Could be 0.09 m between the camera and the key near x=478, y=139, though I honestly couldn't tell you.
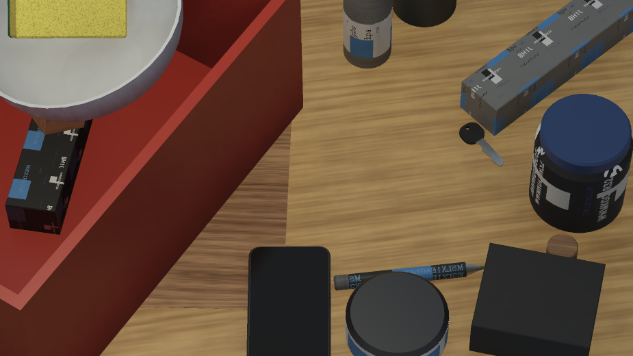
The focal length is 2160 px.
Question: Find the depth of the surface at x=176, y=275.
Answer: About 1.83 m.

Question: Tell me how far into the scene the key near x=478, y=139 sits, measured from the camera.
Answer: Roughly 1.91 m from the viewpoint.

